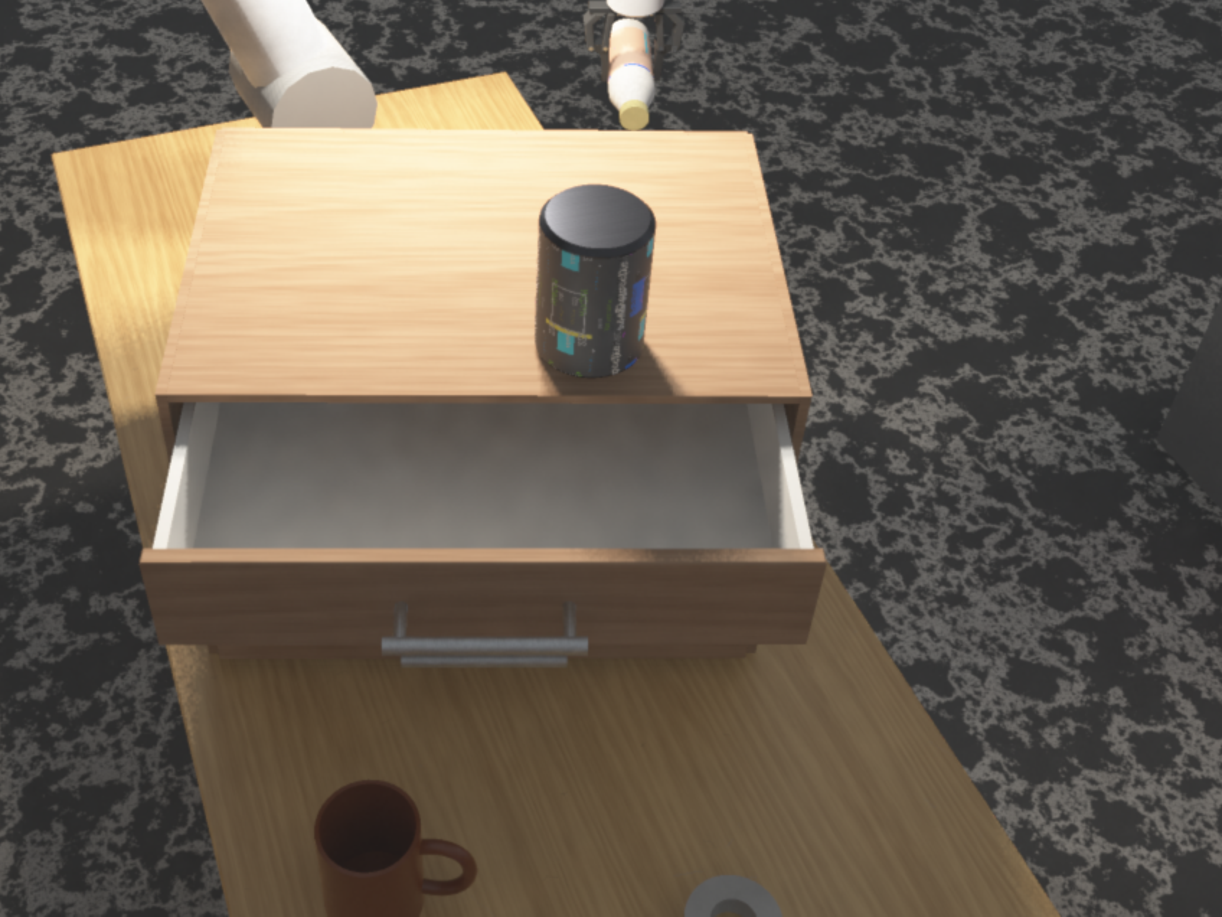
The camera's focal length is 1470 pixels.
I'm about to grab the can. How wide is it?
0.071 m
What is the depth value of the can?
0.909 m
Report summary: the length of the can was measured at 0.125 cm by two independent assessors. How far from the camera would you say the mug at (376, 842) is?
1.016 m
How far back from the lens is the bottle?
1.545 m
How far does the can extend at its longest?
Roughly 0.125 m. The 0.125 cm figure must have the wrong number or unit.
